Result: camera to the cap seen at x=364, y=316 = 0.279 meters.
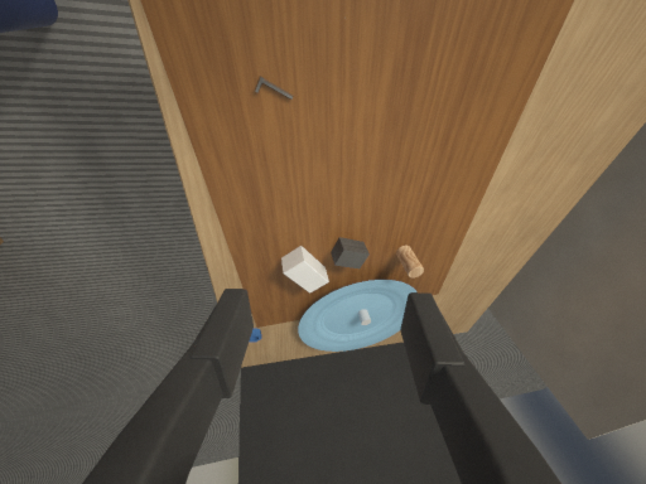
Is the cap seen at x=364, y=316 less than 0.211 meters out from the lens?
no

